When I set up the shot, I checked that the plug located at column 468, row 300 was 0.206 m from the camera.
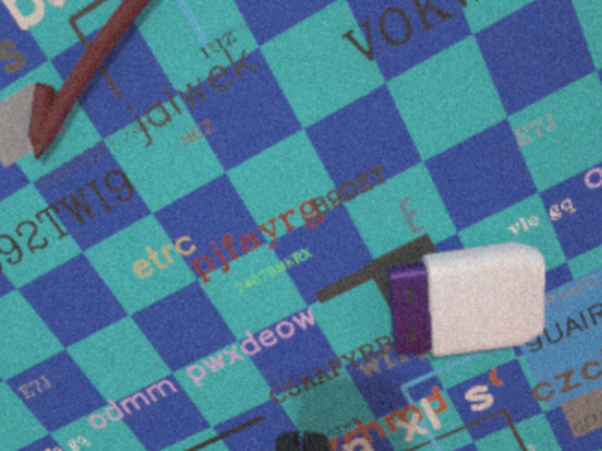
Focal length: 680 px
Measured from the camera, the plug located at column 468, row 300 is 0.206 m away.
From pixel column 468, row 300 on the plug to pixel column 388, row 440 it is 0.065 m.
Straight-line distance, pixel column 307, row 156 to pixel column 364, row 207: 0.024 m.
